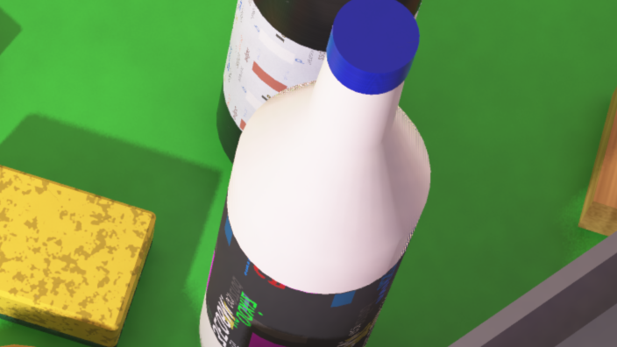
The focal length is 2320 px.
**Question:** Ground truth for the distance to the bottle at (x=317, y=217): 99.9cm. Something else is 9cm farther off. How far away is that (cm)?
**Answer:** 108.9

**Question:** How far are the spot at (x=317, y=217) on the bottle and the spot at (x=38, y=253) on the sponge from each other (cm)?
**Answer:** 24

